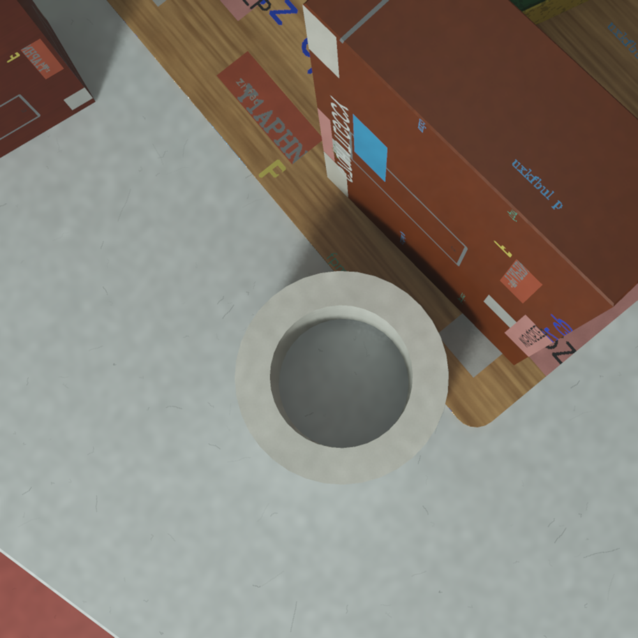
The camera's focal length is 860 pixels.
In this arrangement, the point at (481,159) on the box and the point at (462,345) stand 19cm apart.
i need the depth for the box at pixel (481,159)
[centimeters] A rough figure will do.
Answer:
approx. 28cm
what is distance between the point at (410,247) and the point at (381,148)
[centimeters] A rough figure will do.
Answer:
approx. 10cm
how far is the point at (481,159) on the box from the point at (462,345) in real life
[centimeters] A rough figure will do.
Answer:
19cm
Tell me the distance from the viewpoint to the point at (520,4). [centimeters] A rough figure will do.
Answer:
approx. 45cm
